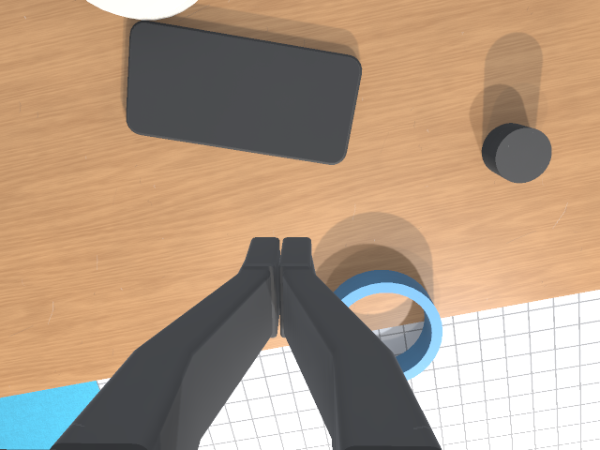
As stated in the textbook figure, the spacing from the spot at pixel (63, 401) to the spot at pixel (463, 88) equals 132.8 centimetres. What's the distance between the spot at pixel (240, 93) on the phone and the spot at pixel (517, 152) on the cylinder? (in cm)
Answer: approximately 20 centimetres
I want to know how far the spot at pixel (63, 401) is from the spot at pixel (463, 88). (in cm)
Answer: 132.8 centimetres
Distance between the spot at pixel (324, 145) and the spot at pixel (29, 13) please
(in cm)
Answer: approximately 22.5 centimetres
